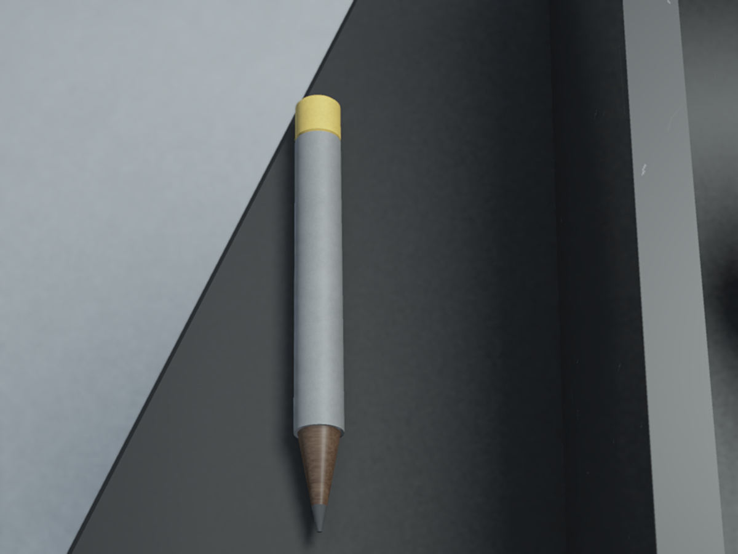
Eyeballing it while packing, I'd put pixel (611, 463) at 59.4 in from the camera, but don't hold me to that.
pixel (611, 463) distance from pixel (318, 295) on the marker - 4.8 in
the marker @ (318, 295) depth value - 17 in
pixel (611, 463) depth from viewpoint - 13.7 in
